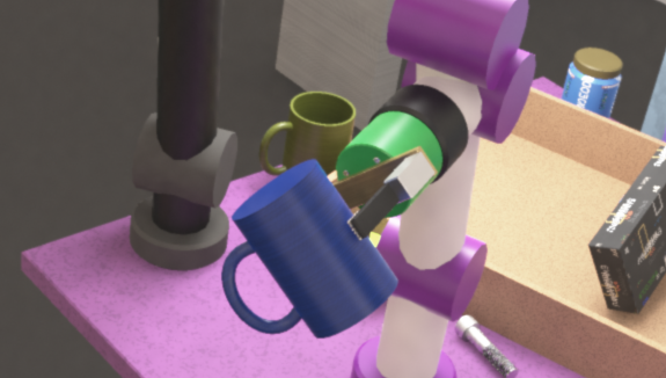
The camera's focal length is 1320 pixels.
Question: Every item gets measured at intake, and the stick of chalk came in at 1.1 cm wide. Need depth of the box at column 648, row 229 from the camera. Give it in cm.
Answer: 147.4 cm

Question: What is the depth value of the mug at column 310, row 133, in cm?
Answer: 154.8 cm

